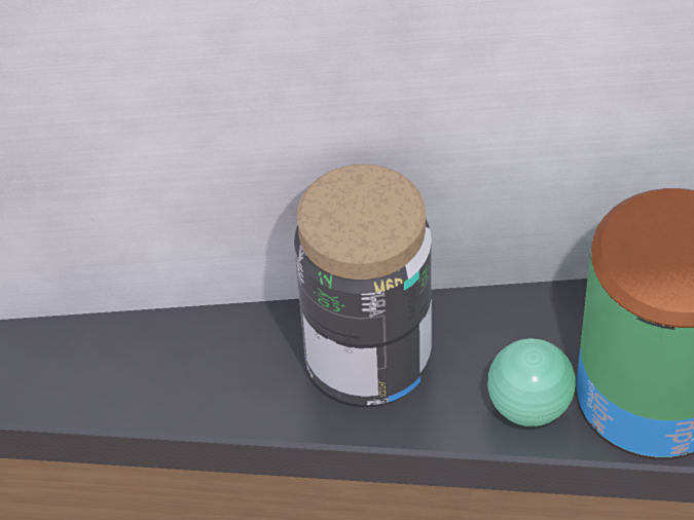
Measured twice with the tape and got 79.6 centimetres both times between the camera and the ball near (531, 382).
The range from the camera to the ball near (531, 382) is 79.6 centimetres.
